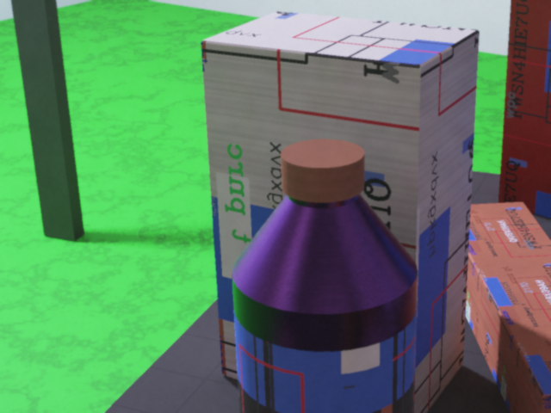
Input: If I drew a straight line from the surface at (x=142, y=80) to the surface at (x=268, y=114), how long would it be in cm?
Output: 293.5
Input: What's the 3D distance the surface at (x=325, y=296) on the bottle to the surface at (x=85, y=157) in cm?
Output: 234
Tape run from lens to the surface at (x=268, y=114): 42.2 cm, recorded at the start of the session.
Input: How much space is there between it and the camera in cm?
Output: 42.2
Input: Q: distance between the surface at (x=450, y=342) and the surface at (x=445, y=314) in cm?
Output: 2.2
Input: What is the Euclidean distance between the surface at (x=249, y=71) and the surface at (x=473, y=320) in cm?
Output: 19.5
